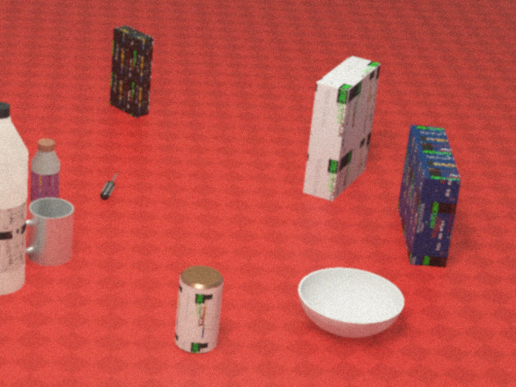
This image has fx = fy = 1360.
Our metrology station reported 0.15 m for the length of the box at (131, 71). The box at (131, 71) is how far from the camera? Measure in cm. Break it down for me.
Real span ≈ 15.0 cm (your figure)
Endpoints: (129, 113), (133, 28)
Apparent span = √((133 - 129)² + (113 - 28)²) = 85 px
Distance from the camera = focal length · real span / apparent span = 1360 · 15.0 / 85 = 240.0 cm
